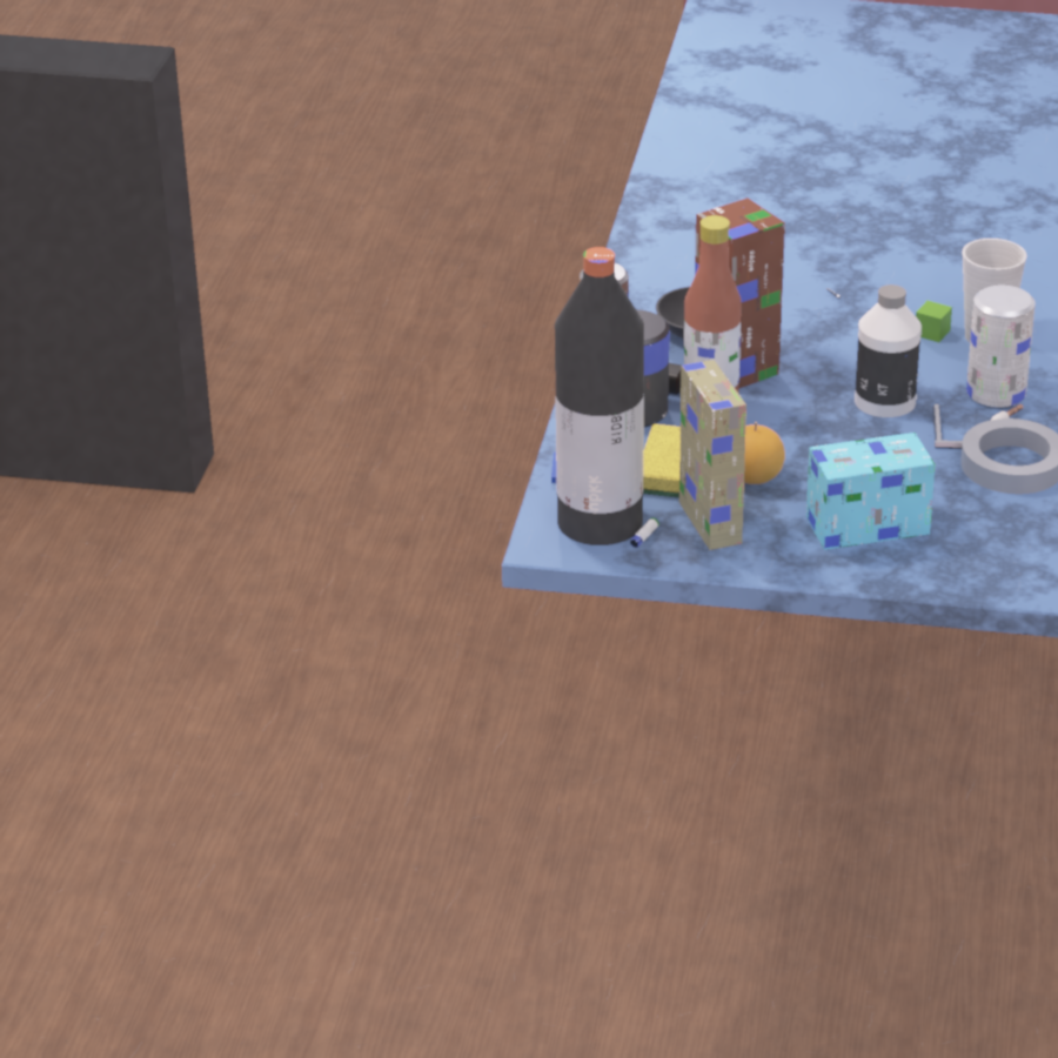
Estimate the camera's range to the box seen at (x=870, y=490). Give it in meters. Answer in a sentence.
I'd estimate 2.79 metres.
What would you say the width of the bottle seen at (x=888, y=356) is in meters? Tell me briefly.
Somewhere near 0.07 metres.
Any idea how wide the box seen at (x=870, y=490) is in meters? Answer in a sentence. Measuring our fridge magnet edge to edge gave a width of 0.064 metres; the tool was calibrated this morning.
It's about 0.13 metres across.
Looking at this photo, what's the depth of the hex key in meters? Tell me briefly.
About 2.98 metres.
